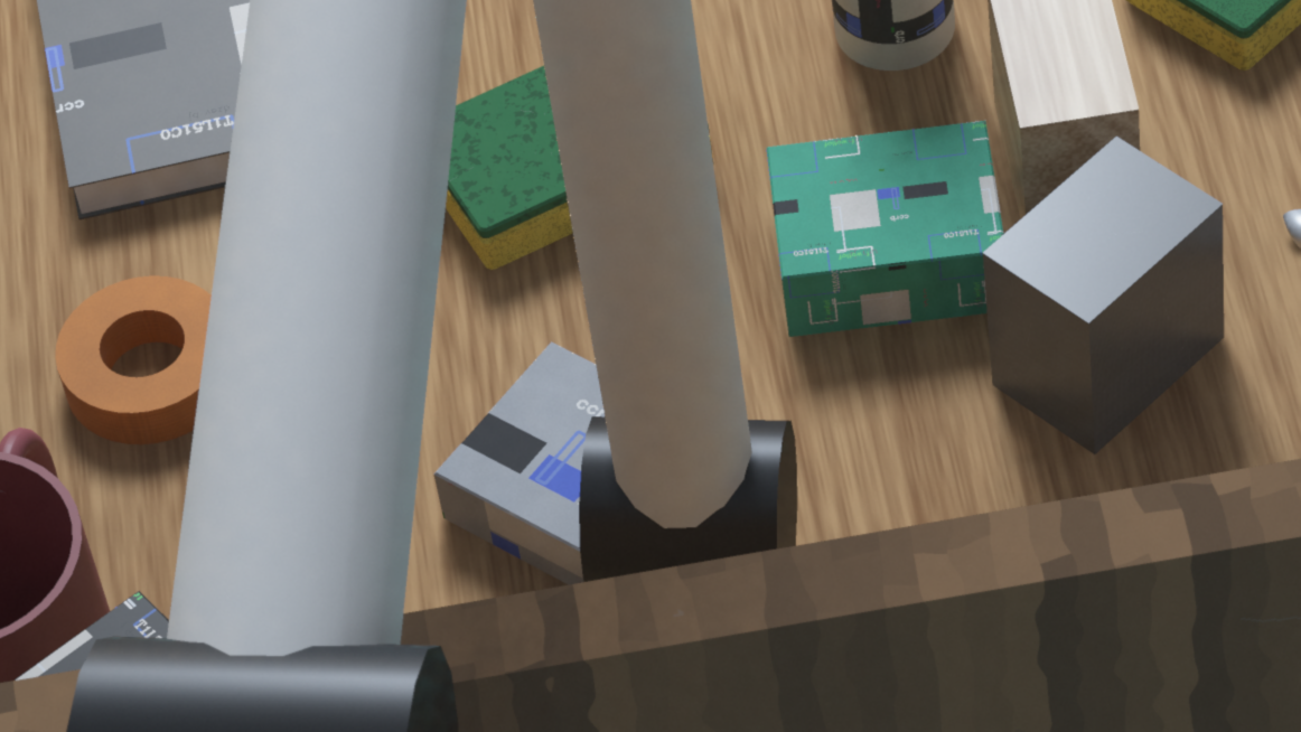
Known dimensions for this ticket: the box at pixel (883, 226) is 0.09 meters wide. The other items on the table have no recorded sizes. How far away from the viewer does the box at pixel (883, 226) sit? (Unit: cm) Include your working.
Physical size = 9.0 cm, as given
Endpoints: (777, 242), (1000, 215)
Size in pixels = √((1000 − 777)² + (242 − 215)²) = 225 px
Focal length ≈ 4750 px
Depth = focal length × physical size / size in pixels = 4750 × 9.0 / 225 = 190.0 cm
